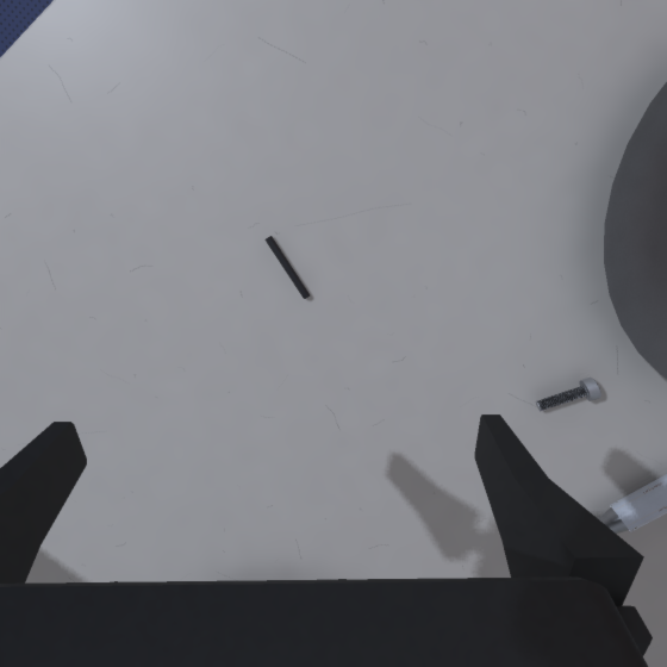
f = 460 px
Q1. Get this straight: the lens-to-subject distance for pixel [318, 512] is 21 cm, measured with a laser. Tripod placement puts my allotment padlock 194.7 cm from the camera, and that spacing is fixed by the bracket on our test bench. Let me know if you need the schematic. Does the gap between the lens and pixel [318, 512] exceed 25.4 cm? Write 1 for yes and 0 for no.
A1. 0

